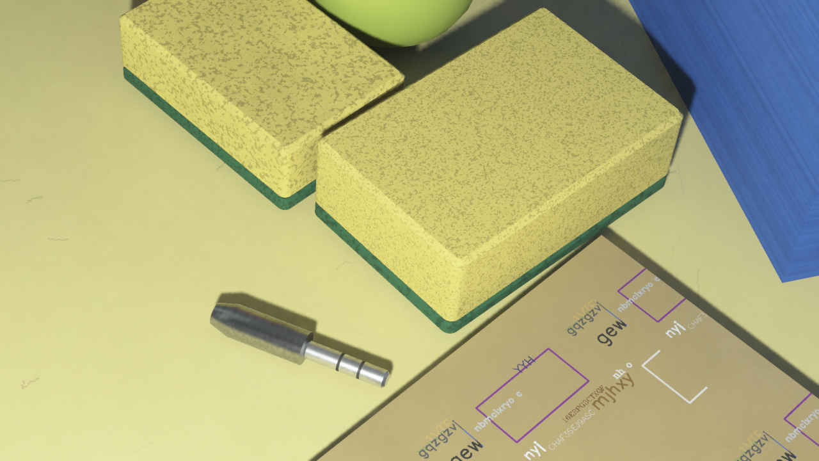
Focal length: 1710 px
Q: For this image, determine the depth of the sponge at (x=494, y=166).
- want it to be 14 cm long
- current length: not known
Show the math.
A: Actual size ≈ 12.0 cm
Opposite edges: (359, 255), (625, 69)
Apparent size = √((625 − 359)² + (255 − 69)²) = 325 px
Depth = focal length × actual size ÷ apparent size = 1710 × 12.0 ÷ 325 = 63.1 cm
